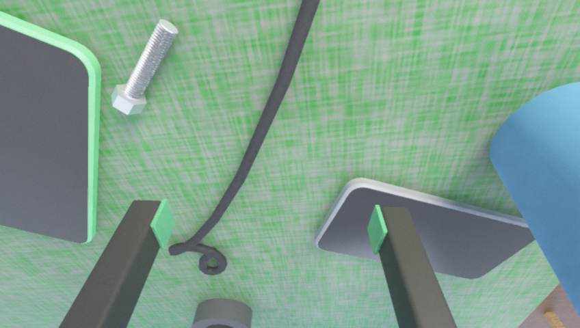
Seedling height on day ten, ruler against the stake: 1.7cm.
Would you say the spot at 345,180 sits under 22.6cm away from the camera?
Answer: yes
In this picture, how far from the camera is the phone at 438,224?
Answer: 18.8cm
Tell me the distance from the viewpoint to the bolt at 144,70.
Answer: 12.2cm
